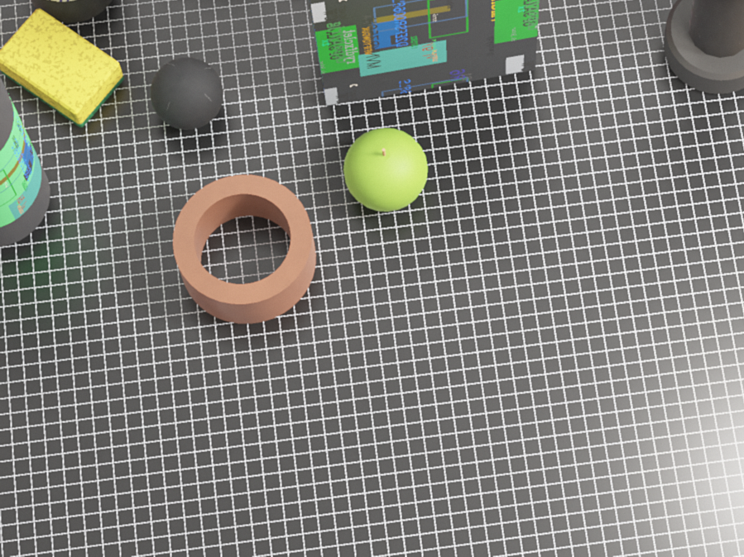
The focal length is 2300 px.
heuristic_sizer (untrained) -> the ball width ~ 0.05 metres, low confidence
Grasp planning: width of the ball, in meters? 0.06 metres
